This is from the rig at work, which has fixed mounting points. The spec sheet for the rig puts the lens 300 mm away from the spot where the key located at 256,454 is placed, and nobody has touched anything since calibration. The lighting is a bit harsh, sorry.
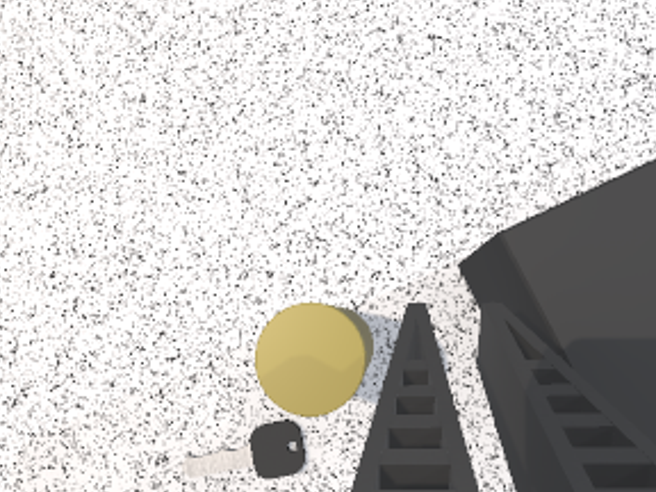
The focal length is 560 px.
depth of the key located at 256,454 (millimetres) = 300
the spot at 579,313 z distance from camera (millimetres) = 179
